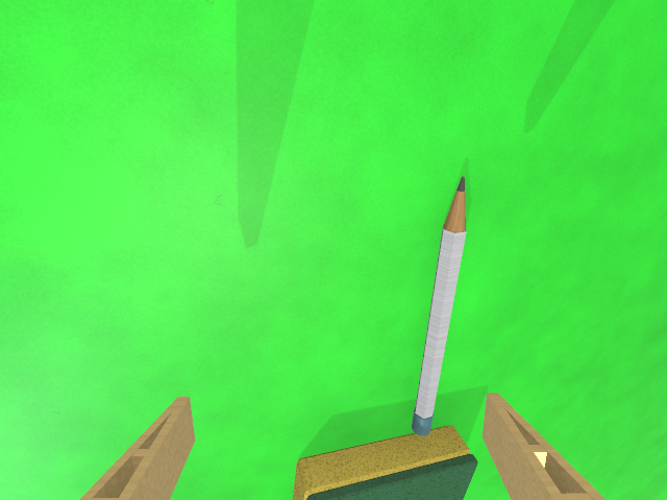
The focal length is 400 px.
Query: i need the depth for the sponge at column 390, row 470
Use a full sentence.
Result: The z-distance from the camera to the sponge at column 390, row 470 is 21.3 cm.
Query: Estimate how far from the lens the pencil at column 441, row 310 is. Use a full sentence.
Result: Relative to the camera, the pencil at column 441, row 310 sits at a depth of 18.3 cm.
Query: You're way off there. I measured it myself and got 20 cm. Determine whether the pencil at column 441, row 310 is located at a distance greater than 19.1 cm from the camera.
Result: Yes.
